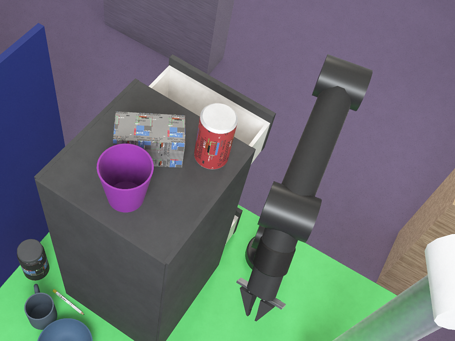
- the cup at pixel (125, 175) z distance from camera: 101 cm.
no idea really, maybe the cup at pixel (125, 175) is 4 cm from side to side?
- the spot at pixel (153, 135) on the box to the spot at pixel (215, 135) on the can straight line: 11 cm.
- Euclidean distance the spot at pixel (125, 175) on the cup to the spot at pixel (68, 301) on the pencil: 60 cm.
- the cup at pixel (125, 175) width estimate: 9 cm.
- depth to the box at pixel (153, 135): 99 cm.
